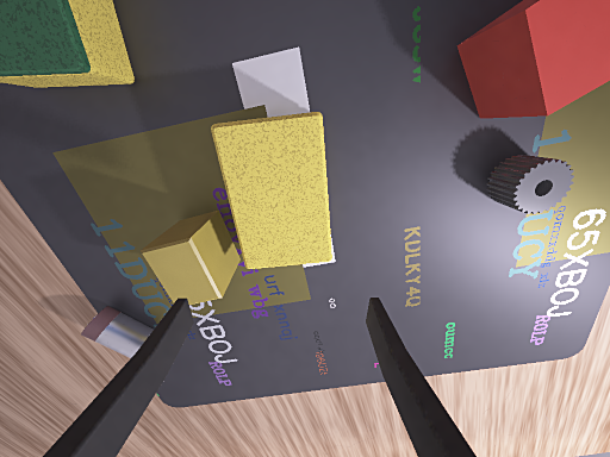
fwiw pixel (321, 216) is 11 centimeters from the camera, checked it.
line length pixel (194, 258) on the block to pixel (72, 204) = 9.4 centimeters.
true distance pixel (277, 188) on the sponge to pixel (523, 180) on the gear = 11.6 centimeters.
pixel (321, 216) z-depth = 11 centimeters.
